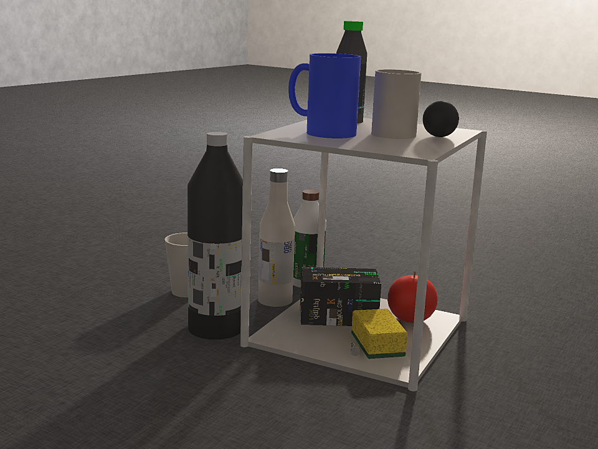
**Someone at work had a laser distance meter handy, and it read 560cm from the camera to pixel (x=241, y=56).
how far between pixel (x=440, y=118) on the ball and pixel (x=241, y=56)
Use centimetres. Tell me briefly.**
Straight line: 468.2 cm.

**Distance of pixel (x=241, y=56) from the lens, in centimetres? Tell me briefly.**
Depth: 560 cm.

